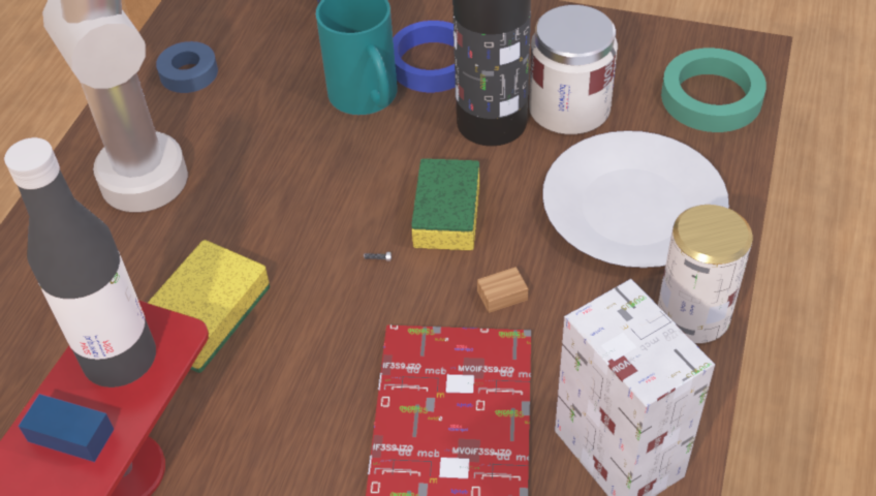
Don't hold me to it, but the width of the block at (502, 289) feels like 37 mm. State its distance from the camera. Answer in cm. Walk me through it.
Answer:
True span ≈ 4.3 cm
Edge pixels: (480, 296), (523, 282)
Span in pixels = √((523 − 480)² + (296 − 282)²) = 45 px
Focal length ≈ 1120 px
Depth = focal length × true span / span in pixels = 1120 × 4.3 / 45 = 107.0 cm
